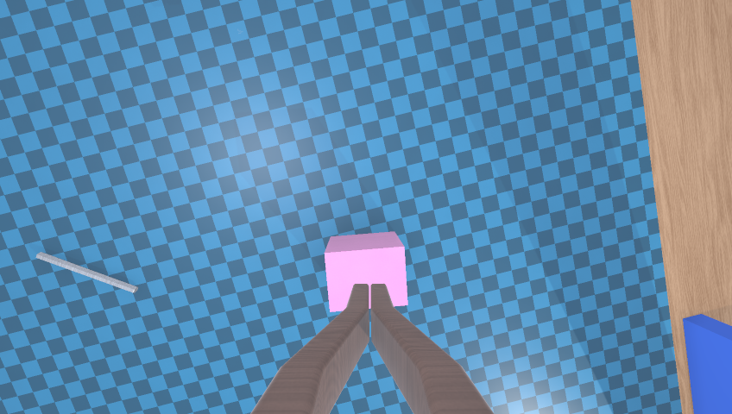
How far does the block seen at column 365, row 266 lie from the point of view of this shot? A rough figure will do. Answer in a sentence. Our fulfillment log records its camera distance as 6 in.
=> Measured from the camera, the block seen at column 365, row 266 is 6 in away.
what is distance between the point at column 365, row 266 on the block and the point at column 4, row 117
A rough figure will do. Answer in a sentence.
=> Measured in 3D, the distance from the point at column 365, row 266 on the block to the point at column 4, row 117 is 9 in.
